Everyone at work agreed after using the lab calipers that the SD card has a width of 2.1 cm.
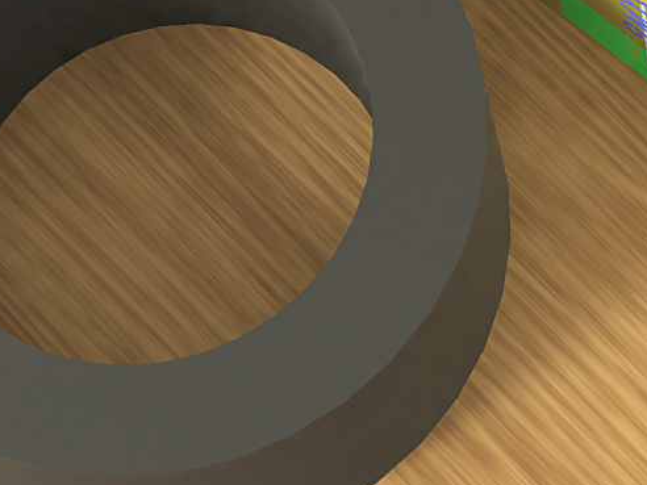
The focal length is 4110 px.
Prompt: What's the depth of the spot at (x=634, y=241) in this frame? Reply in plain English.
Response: Close to 69 cm.

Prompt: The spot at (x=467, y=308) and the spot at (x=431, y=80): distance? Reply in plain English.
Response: They're about 3.8 cm apart.

